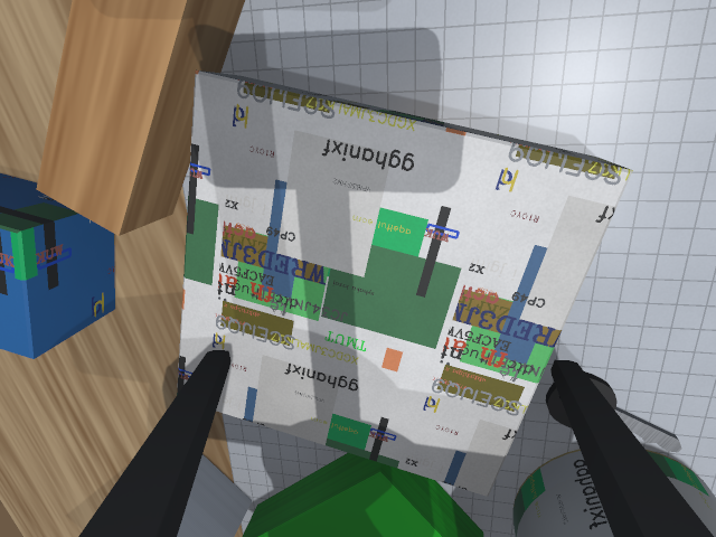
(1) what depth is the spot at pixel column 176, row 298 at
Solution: The spot at pixel column 176, row 298 sits about 185 mm away.
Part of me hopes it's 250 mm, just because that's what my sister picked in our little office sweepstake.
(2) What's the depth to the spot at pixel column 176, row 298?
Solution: Approximately 185 mm.
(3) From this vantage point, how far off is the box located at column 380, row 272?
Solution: Close to 130 mm.
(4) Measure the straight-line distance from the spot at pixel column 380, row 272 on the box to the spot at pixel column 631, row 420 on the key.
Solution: roughly 111 mm
